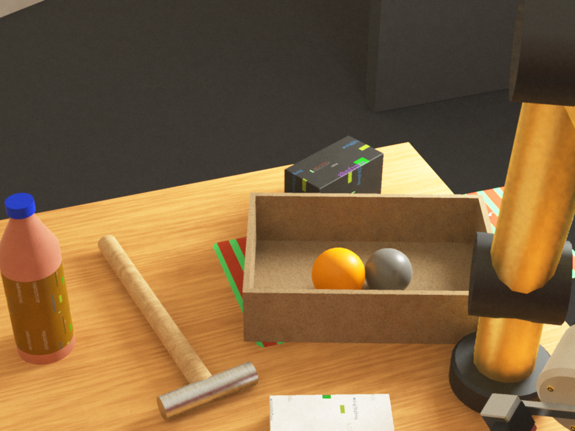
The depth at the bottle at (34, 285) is 106.1 centimeters.
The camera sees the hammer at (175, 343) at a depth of 112.1 centimeters.
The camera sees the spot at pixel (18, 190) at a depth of 290.4 centimeters.
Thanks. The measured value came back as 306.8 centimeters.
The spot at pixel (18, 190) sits 306.8 centimeters from the camera.
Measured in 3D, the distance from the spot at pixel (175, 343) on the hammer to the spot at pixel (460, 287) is 38.6 centimeters.
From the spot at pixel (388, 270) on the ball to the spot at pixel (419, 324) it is 8.5 centimeters.
